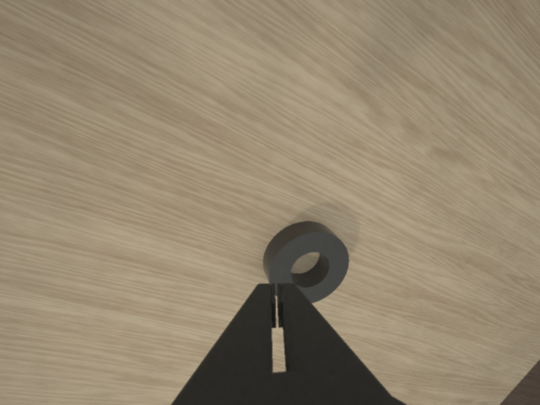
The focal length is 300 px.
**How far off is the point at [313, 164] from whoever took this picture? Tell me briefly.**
The z-distance from the camera to the point at [313, 164] is 0.218 m.

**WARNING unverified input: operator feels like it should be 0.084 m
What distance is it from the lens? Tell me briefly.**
Along the camera's viewing axis, the point at [313, 164] is 0.218 m out.

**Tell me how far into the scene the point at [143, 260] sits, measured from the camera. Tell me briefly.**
The point at [143, 260] is at a depth of 0.211 m.

